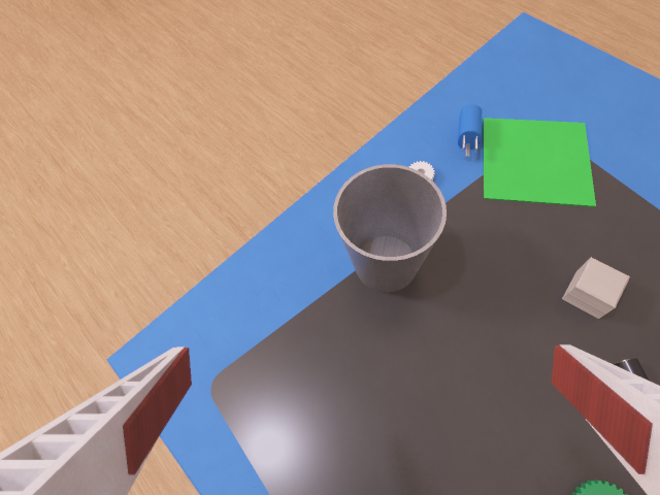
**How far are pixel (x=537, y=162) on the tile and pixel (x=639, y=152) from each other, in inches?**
4.2

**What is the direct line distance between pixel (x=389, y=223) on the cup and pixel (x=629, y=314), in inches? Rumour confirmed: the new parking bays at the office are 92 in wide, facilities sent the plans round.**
8.8

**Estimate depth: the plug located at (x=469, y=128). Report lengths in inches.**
18.1

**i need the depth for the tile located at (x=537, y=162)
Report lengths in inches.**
18.3

